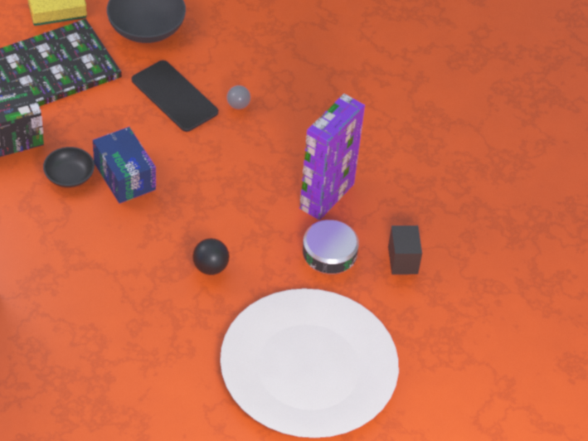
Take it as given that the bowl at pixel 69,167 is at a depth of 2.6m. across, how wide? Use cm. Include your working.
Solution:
Depth ≈ 260.0 cm, as given
Opposite edges: (43, 167), (94, 167)
Size in pixels = 94 - 43 = 51 px
Focal length ≈ 1630 px
Real size = depth · size in pixels / focal length = 260.0 · 51 / 1630 = 8.1 cm
